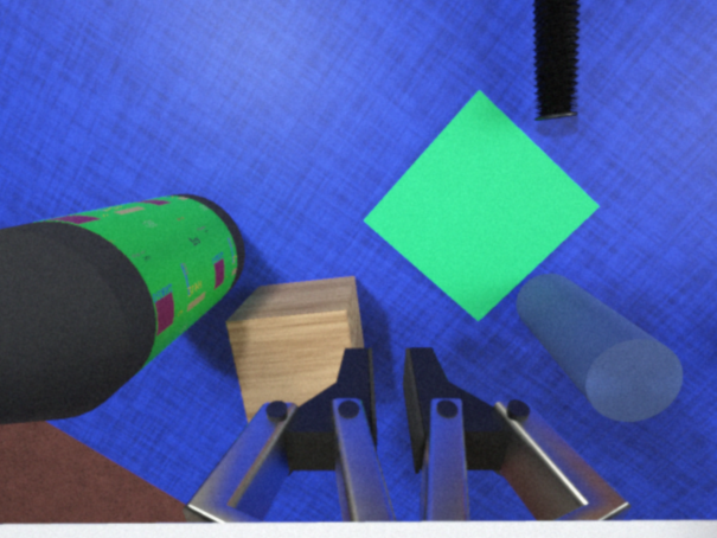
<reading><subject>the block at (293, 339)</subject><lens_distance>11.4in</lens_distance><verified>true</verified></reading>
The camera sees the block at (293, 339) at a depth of 11.4in.
